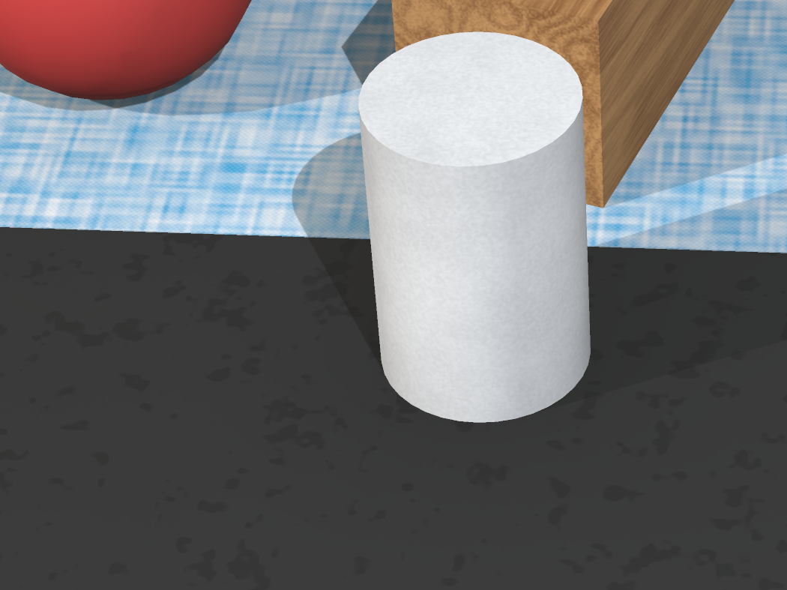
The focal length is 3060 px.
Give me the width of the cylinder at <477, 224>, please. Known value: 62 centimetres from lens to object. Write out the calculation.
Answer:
Distance ≈ 62.0 cm (your figure)
Edges: (370, 232), (586, 222)
Apparent size = √((586 - 370)² + (232 - 222)²) = 216 px
Real size = distance · apparent size / focal length = 62.0 · 216 / 3060 = 4.4 cm
